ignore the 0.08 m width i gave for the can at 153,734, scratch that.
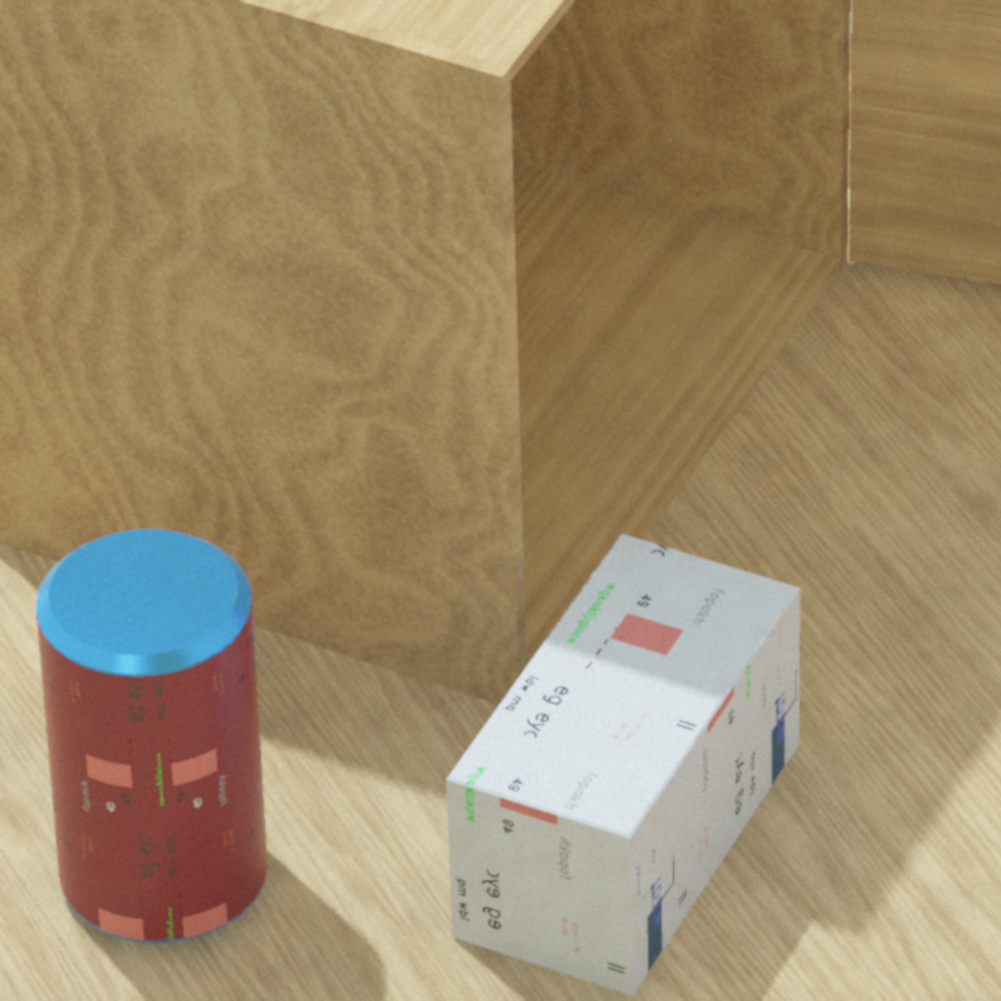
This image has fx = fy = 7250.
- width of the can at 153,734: 0.06 m
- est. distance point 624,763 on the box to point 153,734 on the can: 0.15 m
